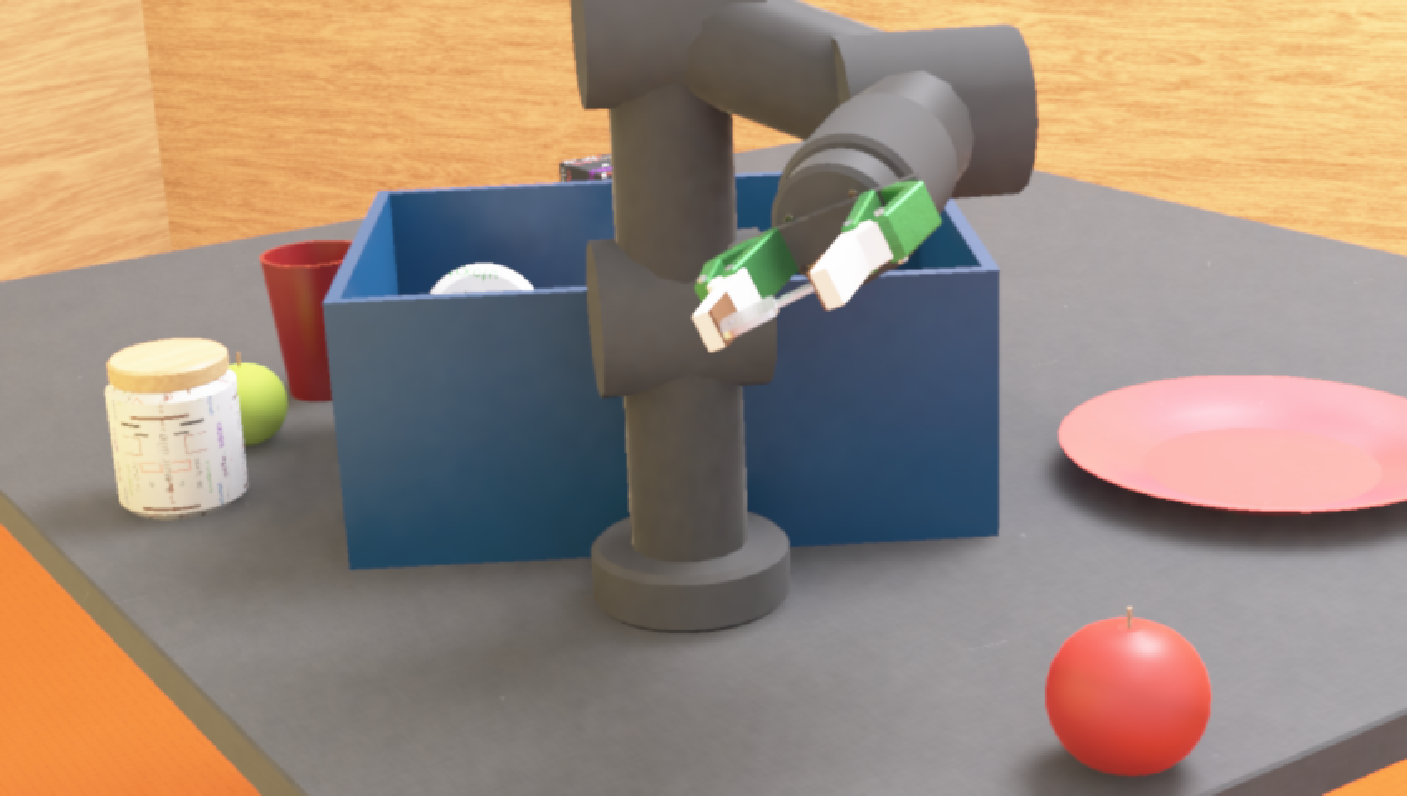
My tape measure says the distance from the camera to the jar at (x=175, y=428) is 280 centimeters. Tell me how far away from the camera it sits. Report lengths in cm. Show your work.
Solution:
Distance = 280.0 cm (from the question)
Answer: 280.0 cm
